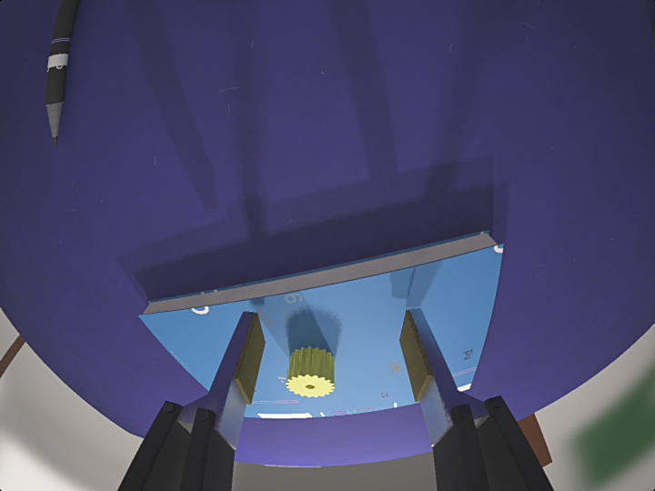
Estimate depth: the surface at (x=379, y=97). ~0.093 meters.
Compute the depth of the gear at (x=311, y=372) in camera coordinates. ~0.132 meters.
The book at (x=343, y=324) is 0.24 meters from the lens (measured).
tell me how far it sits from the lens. 0.24 meters.
